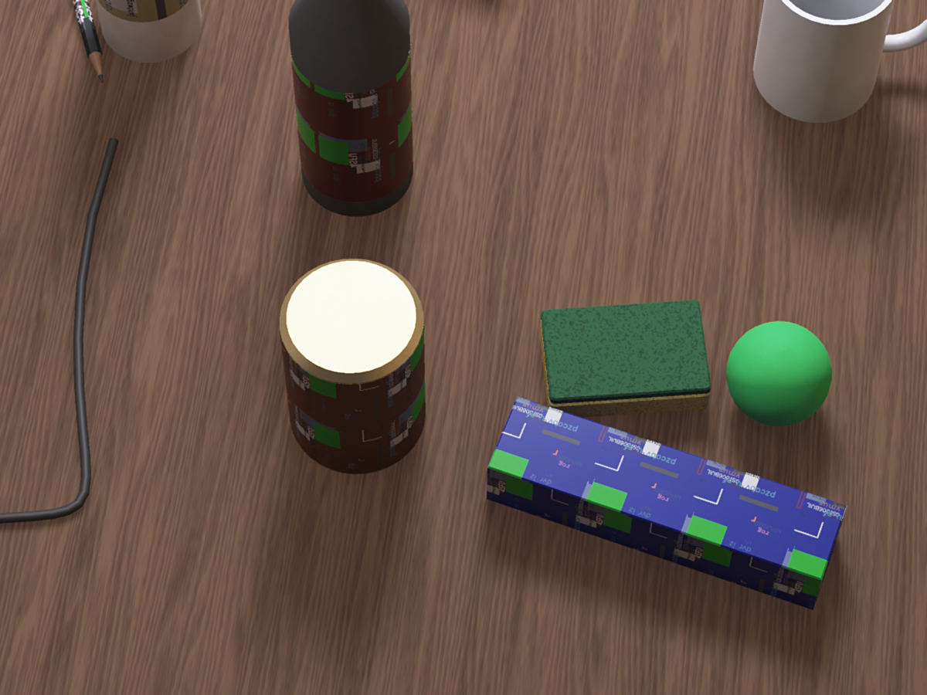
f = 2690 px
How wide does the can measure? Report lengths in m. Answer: Around 0.07 m across.
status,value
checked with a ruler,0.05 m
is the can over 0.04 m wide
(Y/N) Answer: Y.
